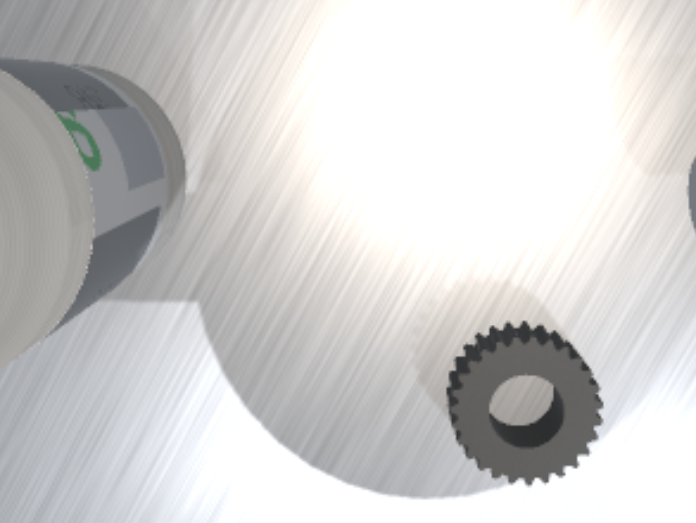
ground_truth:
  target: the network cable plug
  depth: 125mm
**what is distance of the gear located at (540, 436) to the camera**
About 172mm

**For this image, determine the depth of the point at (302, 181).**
About 173mm

